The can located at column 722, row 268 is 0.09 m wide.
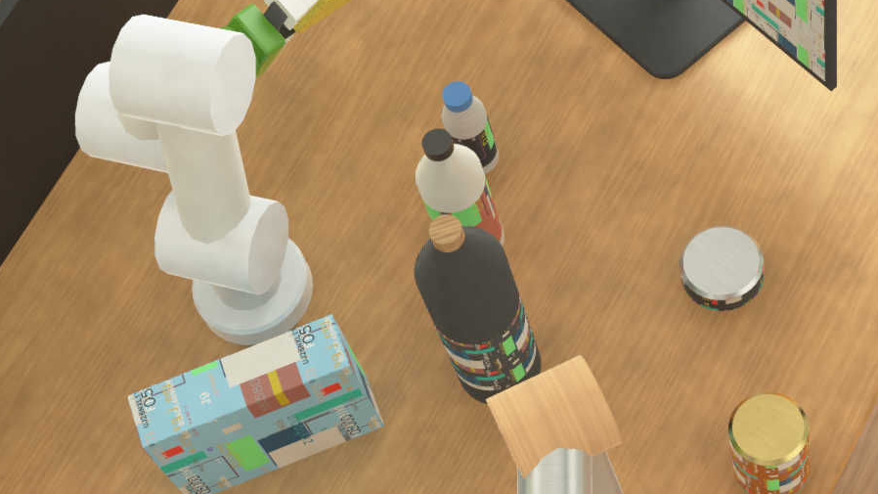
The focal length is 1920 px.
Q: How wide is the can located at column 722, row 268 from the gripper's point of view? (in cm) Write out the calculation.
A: Physical size = 9.0 cm (from the question)
There's nothing to calculate: the width is 9.0 cm.
